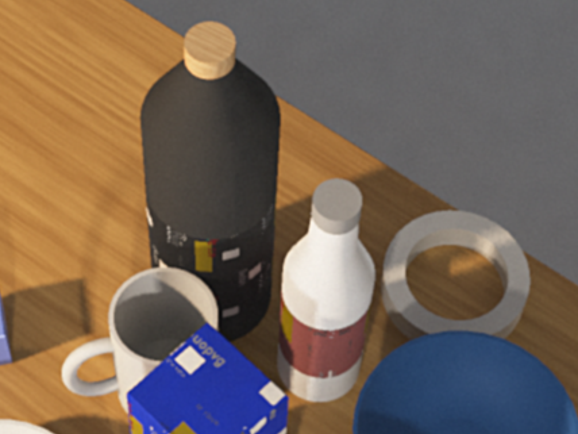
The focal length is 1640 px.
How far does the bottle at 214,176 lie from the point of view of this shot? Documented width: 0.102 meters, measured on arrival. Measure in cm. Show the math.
Physical span ≈ 10.2 cm (as stated)
Edges: (145, 181), (277, 181)
Apparent span = 277 − 145 = 132 px
Distance from the camera = focal length × physical span ÷ apparent span = 1640 × 10.2 ÷ 132 = 126.7 cm
